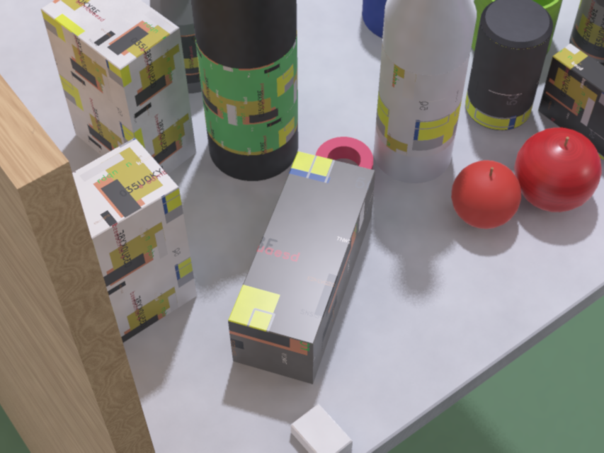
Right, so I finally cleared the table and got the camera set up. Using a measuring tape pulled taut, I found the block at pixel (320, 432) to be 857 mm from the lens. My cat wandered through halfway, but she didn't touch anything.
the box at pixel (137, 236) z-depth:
825 mm.
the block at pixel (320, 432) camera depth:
857 mm.
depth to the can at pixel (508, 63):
976 mm.
